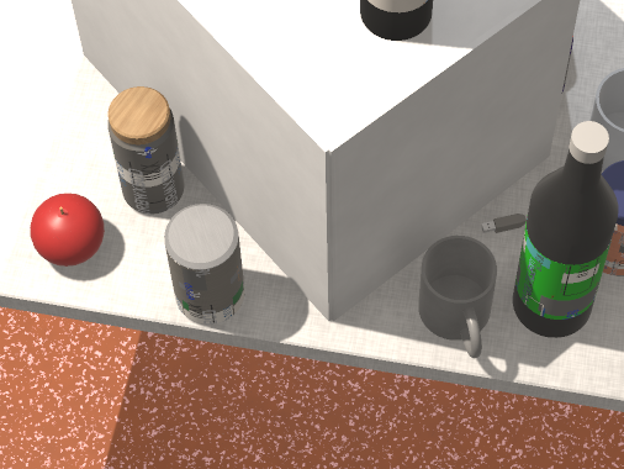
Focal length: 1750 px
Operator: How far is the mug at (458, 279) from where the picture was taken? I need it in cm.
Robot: Looks like 167 centimeters.
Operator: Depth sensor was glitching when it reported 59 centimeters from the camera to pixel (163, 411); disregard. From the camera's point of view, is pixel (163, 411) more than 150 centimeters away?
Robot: yes
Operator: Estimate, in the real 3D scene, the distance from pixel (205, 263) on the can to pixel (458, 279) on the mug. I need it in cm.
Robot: Just about 26 centimeters.
